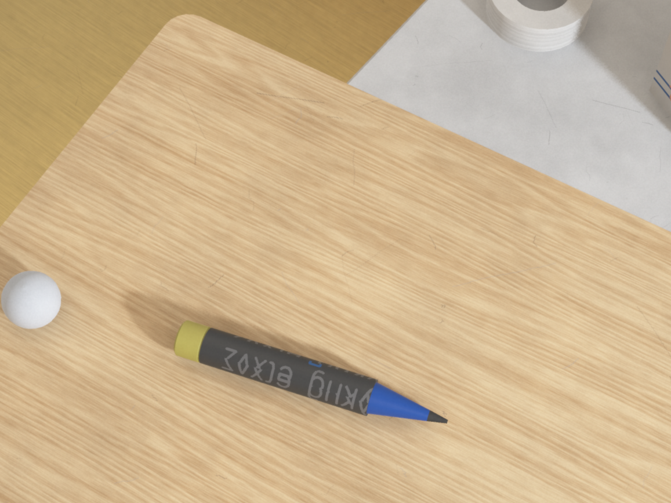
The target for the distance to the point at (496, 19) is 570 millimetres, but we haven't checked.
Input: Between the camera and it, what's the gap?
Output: Close to 653 millimetres.
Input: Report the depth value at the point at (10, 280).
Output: Estimated at 564 millimetres.
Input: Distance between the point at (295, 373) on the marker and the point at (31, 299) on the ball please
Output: Around 129 millimetres, point to point.
